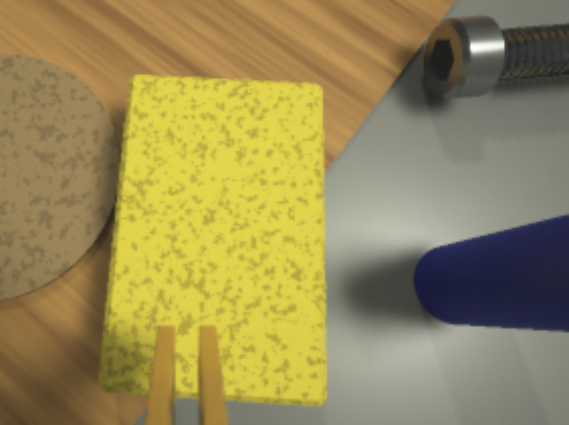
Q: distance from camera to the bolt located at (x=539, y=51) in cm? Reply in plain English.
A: About 19.7 cm.
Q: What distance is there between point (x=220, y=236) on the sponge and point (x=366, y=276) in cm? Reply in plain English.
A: About 6.7 cm.
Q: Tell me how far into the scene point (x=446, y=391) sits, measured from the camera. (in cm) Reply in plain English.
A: Around 19 cm.
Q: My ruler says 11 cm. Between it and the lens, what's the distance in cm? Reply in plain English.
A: Depth: 11 cm.
